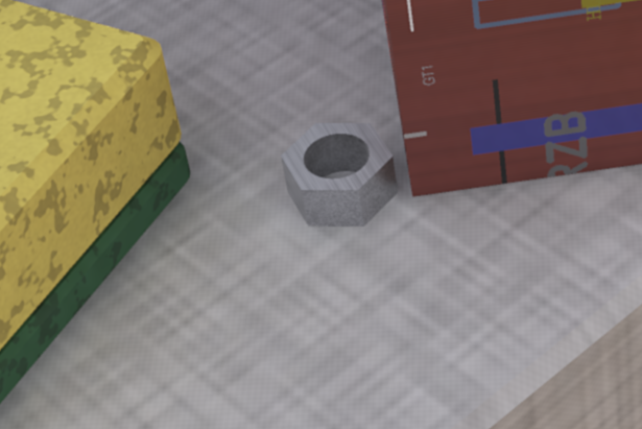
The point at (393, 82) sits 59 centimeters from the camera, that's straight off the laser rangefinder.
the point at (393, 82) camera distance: 59 centimeters
